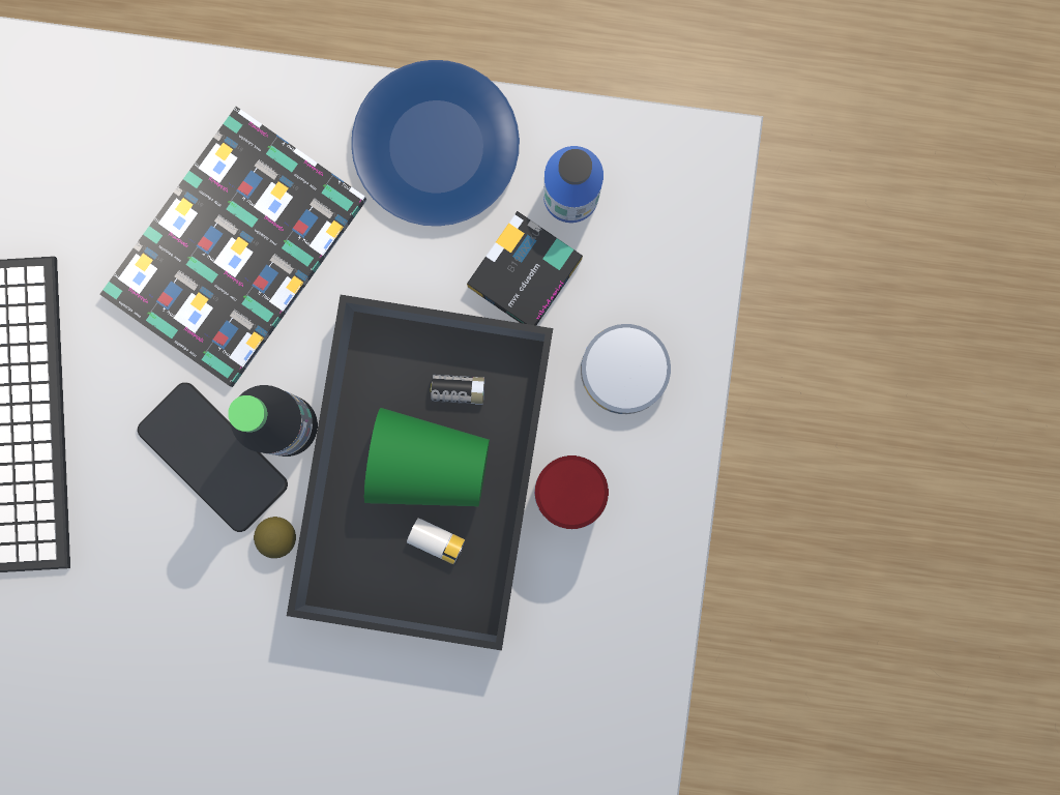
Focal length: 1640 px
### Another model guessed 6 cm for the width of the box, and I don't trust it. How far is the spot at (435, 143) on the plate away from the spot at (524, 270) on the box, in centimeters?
16 cm

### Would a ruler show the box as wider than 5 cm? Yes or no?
yes

